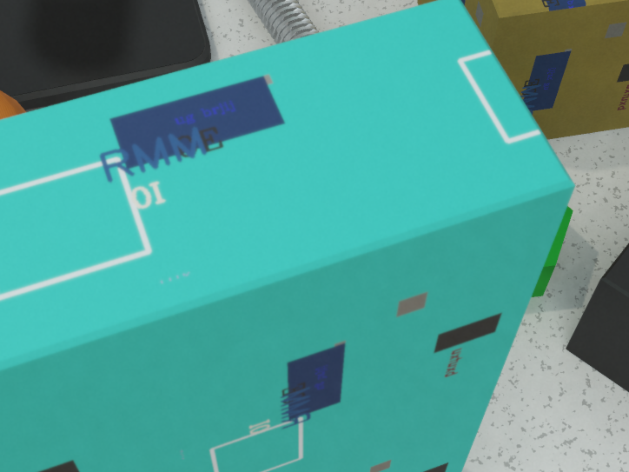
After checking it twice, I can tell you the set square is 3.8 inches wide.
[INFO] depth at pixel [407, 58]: 6 inches
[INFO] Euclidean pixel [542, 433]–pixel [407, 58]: 7.6 inches
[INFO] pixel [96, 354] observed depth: 5.2 inches
